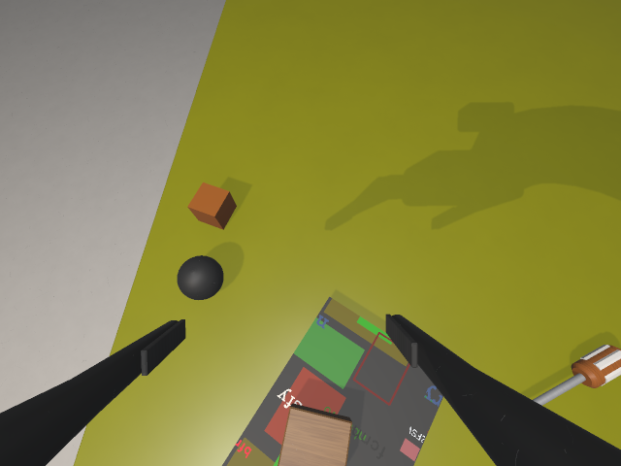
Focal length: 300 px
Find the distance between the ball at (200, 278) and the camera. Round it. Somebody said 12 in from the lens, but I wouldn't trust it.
11 in.
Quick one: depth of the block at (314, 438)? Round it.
9 in.
